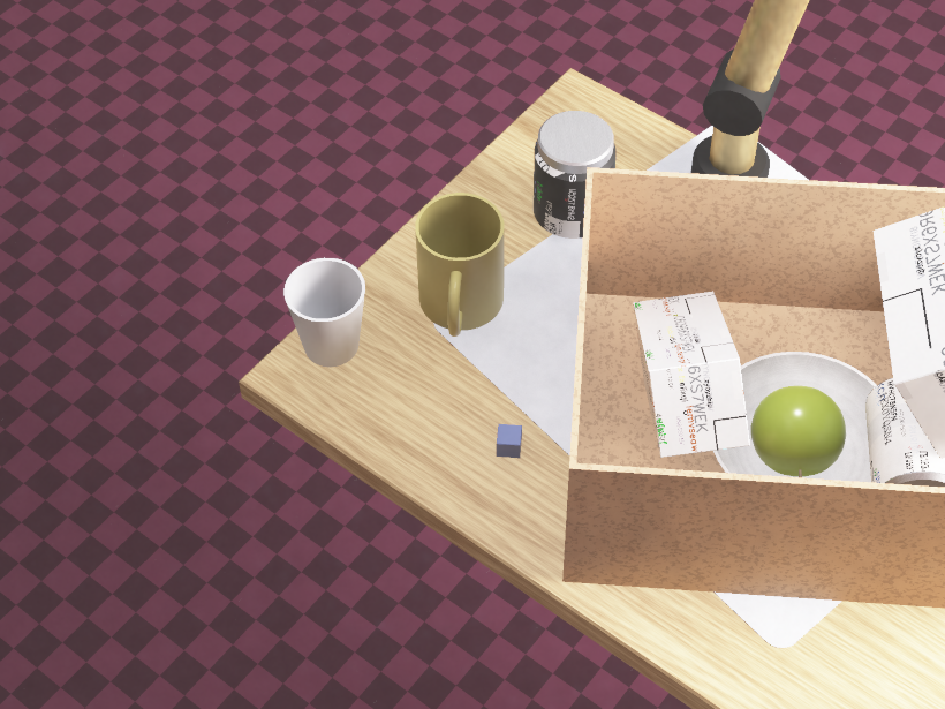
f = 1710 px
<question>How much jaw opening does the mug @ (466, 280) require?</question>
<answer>0.08 metres</answer>
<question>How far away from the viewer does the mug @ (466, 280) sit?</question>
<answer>1.5 metres</answer>
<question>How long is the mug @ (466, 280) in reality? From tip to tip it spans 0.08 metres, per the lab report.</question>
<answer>0.08 metres</answer>
